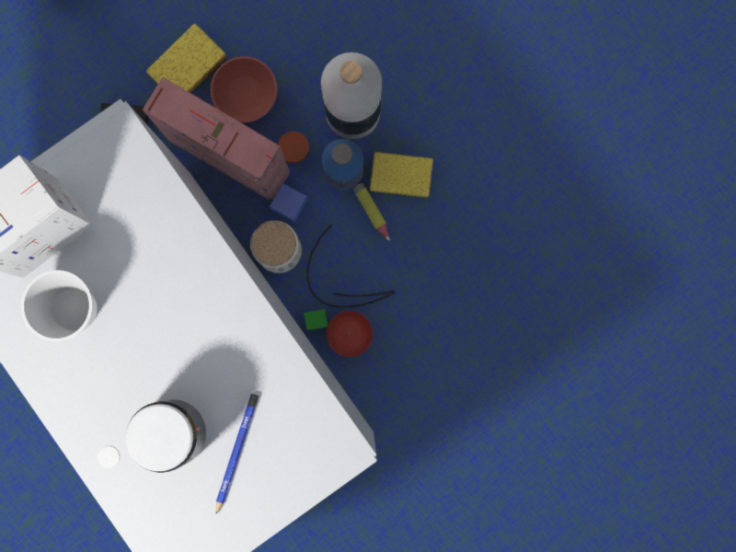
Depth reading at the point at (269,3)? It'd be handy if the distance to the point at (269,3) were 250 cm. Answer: 227 cm
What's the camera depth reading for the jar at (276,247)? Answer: 211 cm
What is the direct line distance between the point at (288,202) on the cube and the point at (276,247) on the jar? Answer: 12 cm
